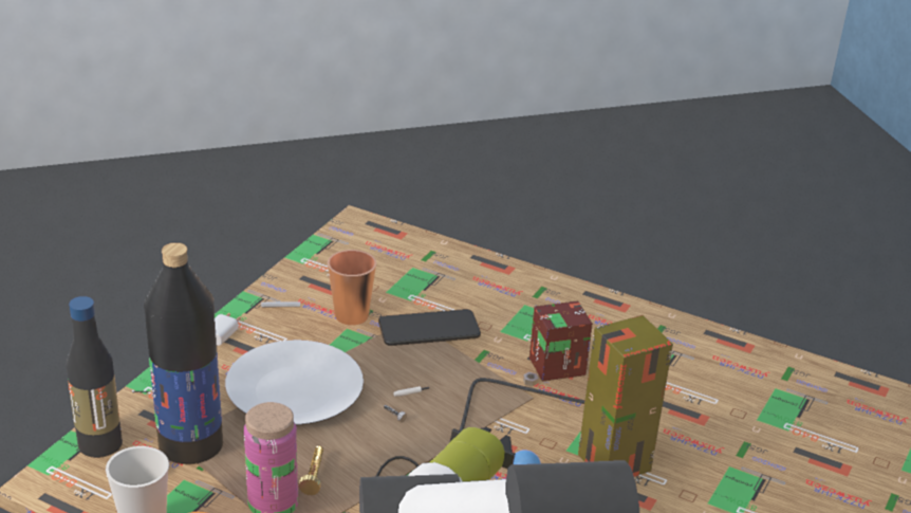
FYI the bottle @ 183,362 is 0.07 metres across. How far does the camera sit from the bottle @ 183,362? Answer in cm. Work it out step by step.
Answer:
Actual span = 7.0 cm (given)
Edges: (149, 356), (216, 351)
Span in pixels = sqrt((216 - 149)^2 + (356 - 351)^2) = 67 px
Focal length: about 1380 px
Distance = focal length * actual span / span in pixels = 1380 * 7.0 / 67 = 144.2 cm
